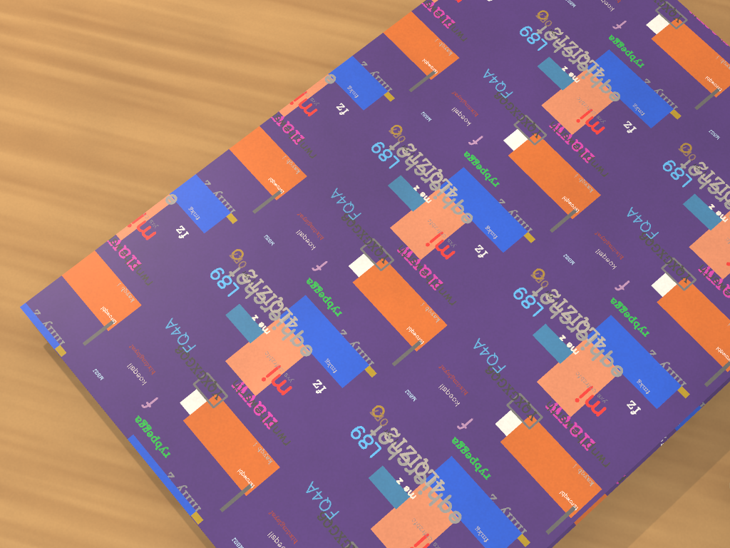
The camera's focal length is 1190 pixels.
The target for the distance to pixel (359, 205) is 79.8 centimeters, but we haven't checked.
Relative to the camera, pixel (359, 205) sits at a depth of 39.1 centimeters.
